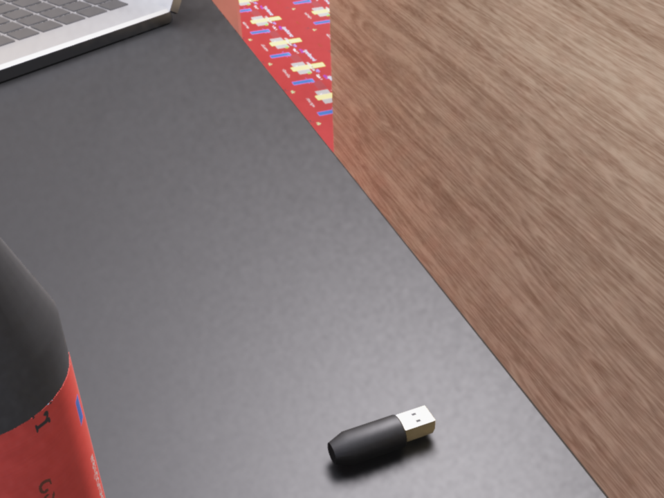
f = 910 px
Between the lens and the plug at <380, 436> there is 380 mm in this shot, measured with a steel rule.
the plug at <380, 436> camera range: 380 mm.
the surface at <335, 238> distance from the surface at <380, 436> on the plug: 172 mm.
